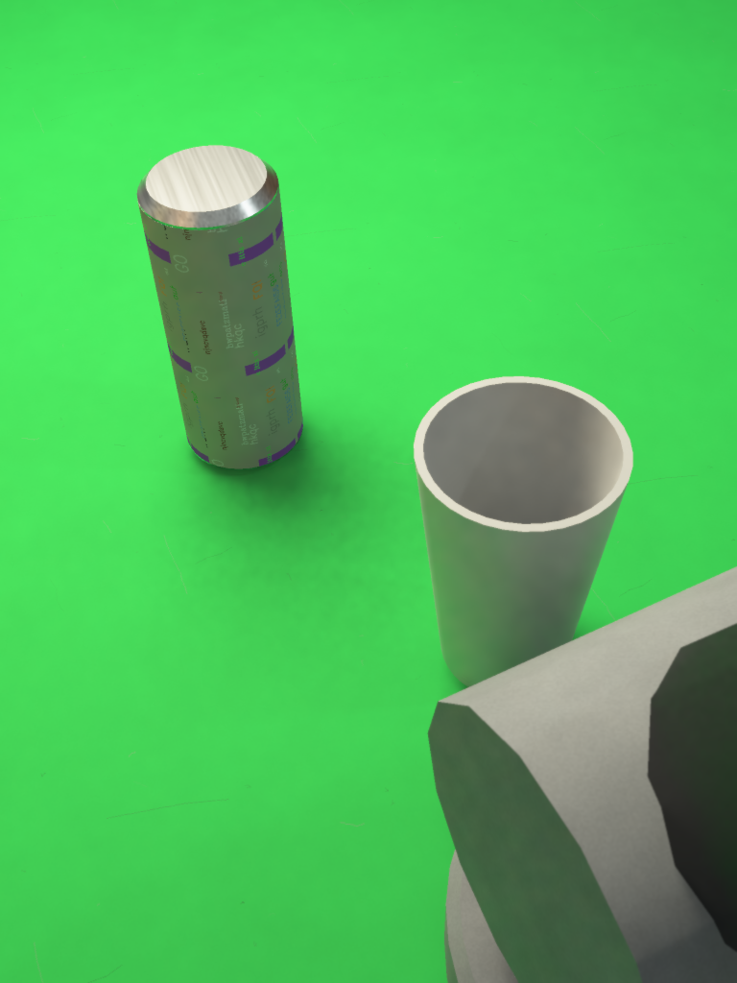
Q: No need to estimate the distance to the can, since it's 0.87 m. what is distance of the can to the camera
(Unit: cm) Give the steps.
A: Depth ≈ 87.0 cm, as given
Answer: 87.0 cm
